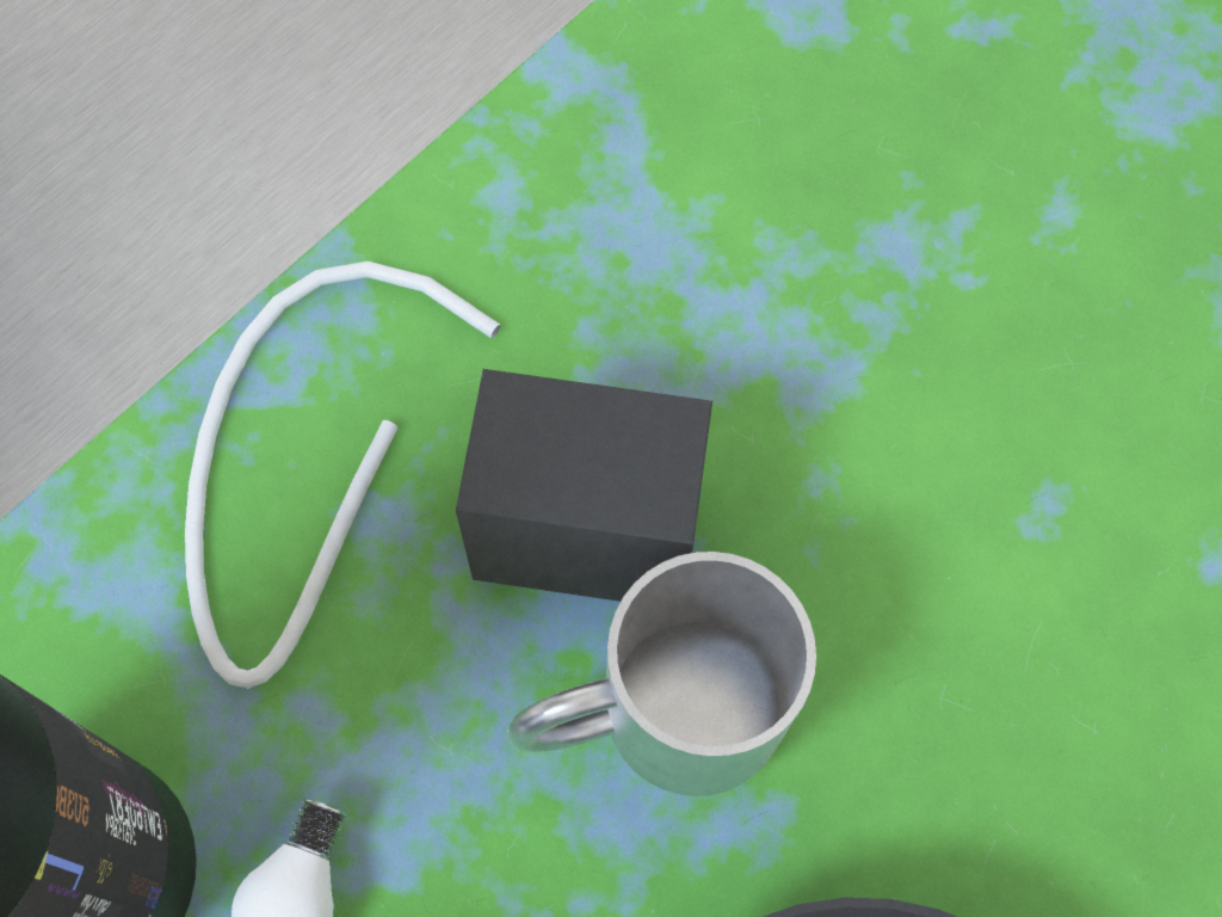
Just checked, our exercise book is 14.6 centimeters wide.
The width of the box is 8 centimeters.
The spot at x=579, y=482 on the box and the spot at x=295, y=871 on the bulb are 16.4 centimeters apart.
